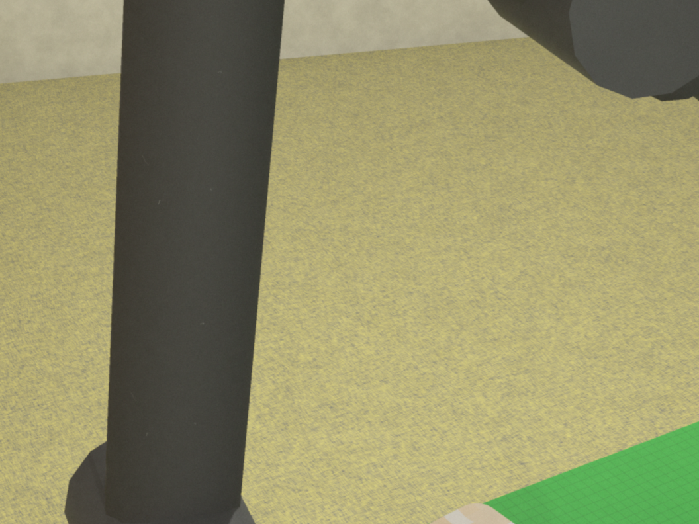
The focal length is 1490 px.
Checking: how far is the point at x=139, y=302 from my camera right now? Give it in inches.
27.1
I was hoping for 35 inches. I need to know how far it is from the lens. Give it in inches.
27.1
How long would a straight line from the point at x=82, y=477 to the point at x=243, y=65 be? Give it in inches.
10.7
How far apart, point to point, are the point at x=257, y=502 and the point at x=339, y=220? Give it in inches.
38.5
